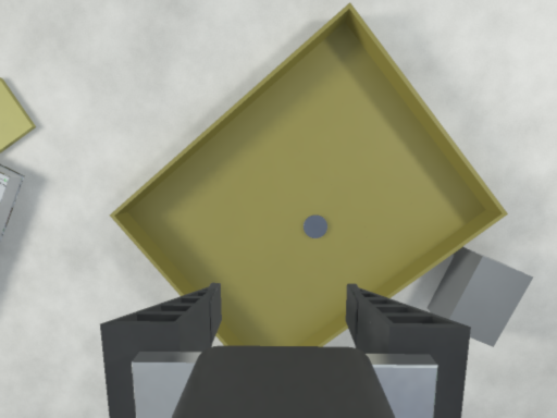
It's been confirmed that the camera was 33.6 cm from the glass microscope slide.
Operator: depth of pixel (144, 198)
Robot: 29.7 cm
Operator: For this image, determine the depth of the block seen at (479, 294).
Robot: 26 cm
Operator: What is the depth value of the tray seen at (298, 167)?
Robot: 28.5 cm
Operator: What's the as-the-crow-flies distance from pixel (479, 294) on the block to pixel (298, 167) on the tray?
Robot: 19.4 cm
